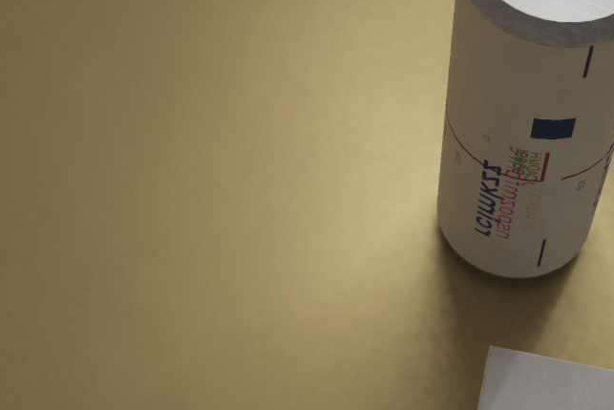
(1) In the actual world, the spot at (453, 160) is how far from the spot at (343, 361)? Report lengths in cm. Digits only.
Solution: 7.7
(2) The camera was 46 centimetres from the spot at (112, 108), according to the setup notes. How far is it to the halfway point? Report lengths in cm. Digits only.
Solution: 23
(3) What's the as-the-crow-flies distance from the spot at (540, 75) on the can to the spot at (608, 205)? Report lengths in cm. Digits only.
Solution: 12.8
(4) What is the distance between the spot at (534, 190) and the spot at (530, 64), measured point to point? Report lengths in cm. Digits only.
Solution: 6.1
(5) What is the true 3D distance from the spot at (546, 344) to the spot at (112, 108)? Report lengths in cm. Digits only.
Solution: 18.2
